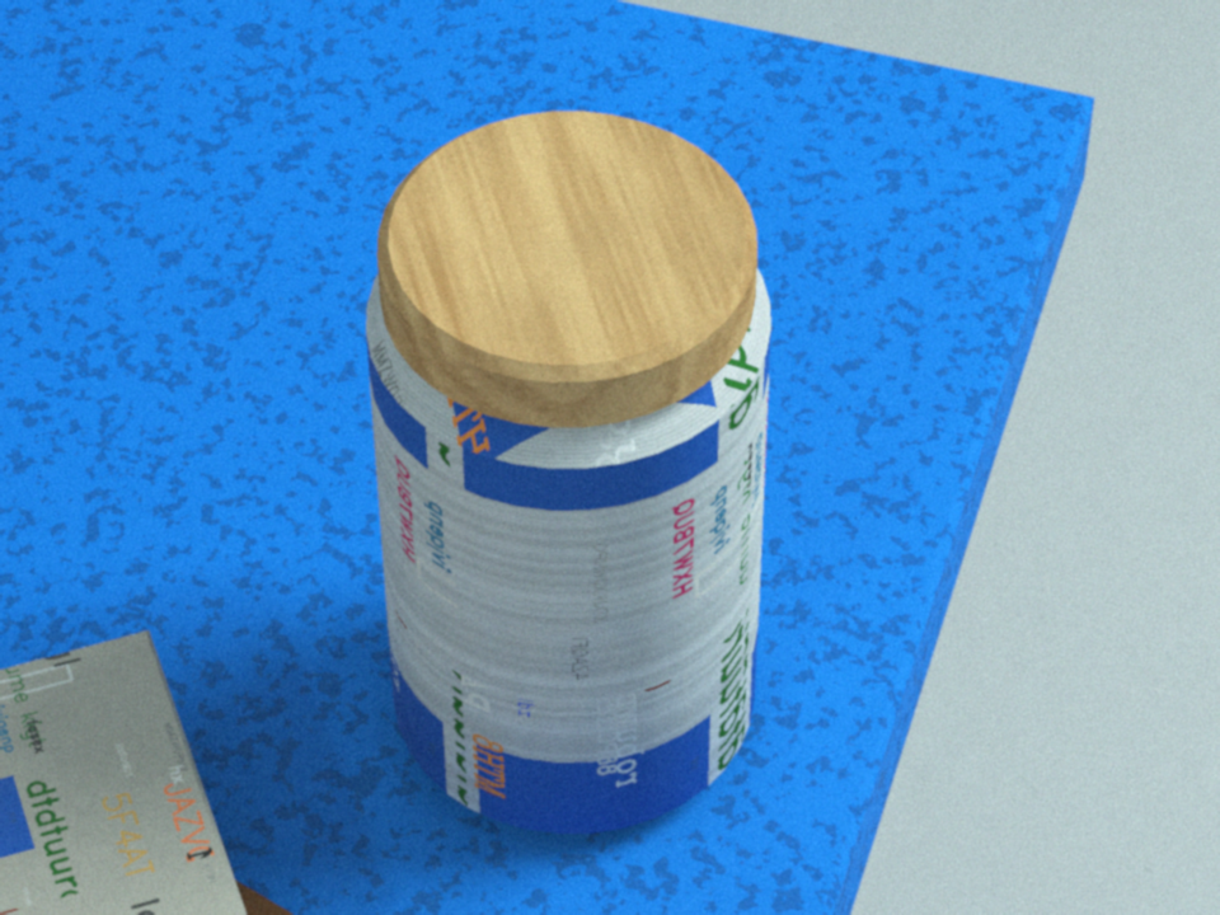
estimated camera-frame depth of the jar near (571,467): 61.5cm.
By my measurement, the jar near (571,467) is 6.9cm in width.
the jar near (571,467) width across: 6.9cm.
